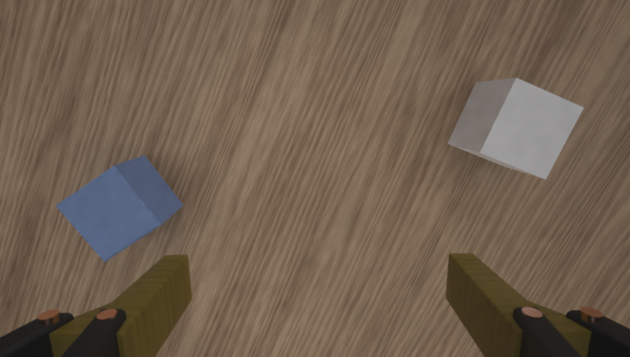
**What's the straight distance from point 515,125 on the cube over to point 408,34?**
66 millimeters.

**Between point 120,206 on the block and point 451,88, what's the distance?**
165 millimeters.

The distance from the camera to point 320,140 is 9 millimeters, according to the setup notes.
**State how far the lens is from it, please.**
That 9 millimeters doesn't fit this picture. I'd estimate 178 millimeters.

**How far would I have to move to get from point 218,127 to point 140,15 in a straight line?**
61 millimeters.

